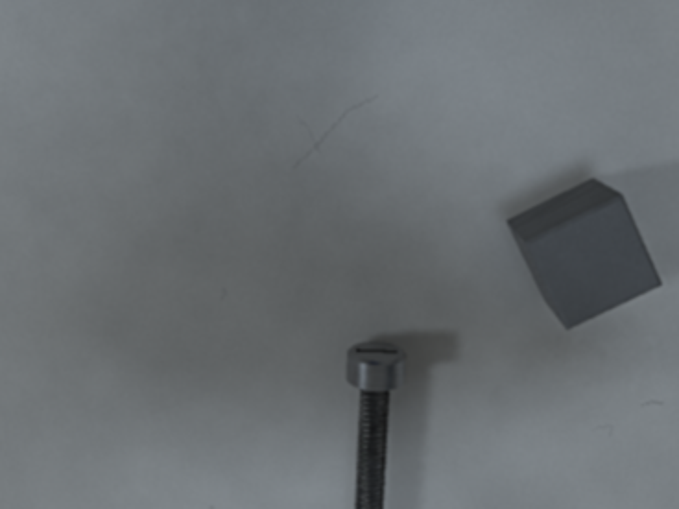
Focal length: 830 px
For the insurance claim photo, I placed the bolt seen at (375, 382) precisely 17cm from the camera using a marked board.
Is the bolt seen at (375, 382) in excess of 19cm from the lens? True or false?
False

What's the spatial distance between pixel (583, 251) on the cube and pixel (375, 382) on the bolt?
5cm

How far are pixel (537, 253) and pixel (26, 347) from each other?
11cm

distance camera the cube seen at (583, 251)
16cm

